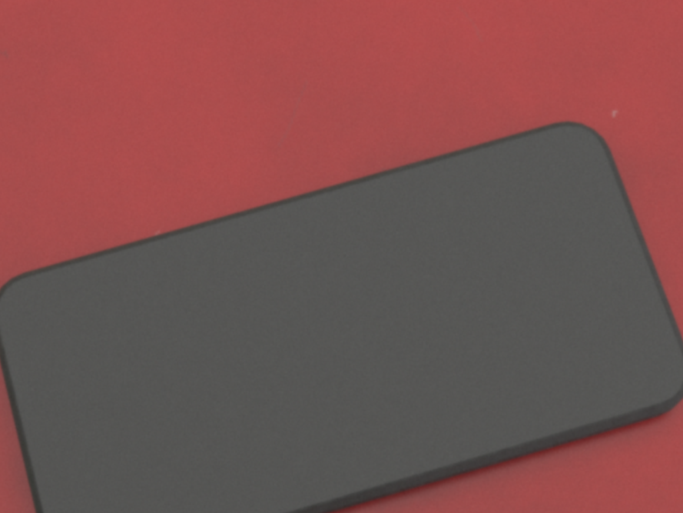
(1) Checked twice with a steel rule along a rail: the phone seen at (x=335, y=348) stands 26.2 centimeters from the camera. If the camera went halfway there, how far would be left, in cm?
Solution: 13.1 centimeters
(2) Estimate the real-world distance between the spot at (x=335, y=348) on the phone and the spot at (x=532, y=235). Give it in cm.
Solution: 4.1 centimeters
